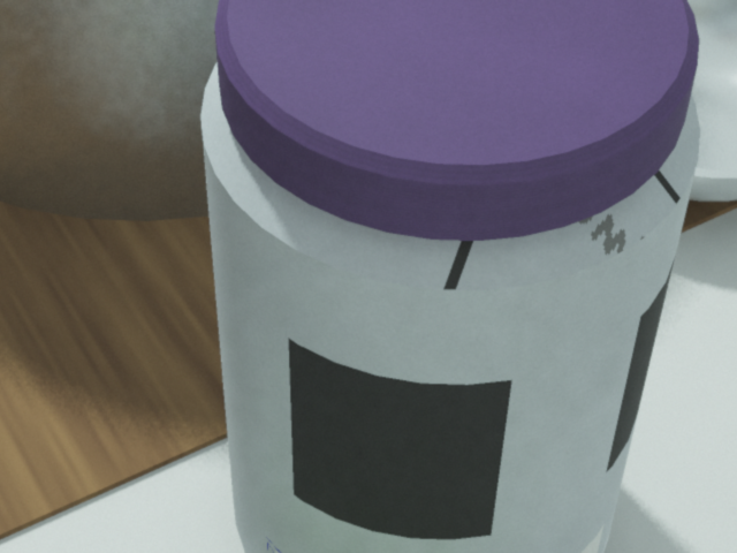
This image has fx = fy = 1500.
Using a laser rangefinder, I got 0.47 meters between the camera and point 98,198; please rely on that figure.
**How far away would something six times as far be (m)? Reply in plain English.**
It works out to 2.82 meters.

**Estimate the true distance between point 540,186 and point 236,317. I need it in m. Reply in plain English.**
It comes to 0.08 meters.

